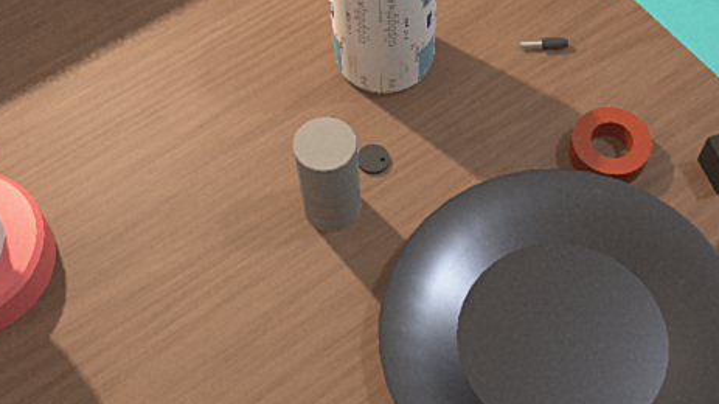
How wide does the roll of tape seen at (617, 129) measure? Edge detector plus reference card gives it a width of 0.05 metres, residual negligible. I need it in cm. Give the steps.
Physical size ~ 5.0 cm (from the question)
So the width is 5.0 cm.
